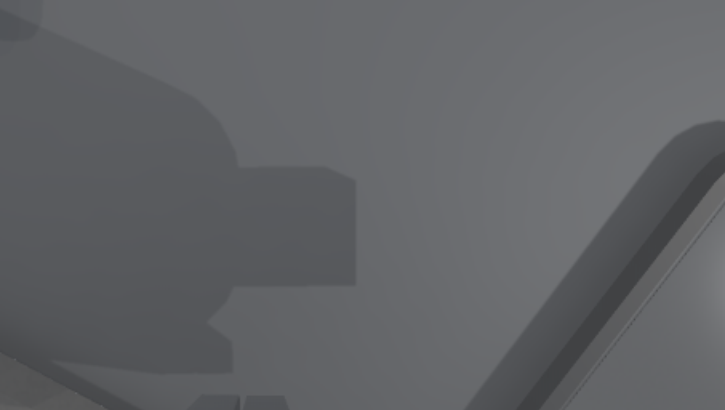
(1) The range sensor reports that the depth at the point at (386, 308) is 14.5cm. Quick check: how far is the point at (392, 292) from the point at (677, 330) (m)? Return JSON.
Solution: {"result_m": 0.048}
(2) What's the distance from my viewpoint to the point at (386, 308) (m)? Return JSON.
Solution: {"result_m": 0.145}
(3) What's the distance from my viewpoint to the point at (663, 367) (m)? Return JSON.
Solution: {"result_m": 0.141}
